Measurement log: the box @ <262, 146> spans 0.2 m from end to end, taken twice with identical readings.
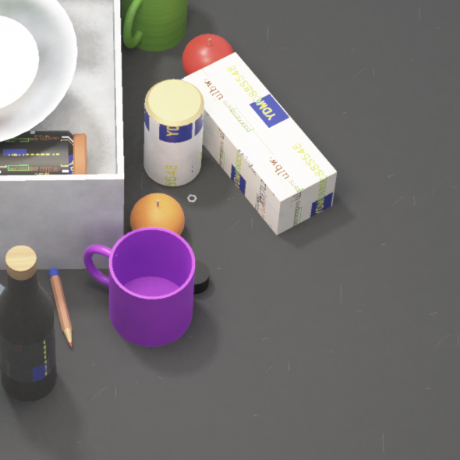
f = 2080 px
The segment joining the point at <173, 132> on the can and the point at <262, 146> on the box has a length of 0.1 m.
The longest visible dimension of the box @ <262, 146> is 0.2 m.
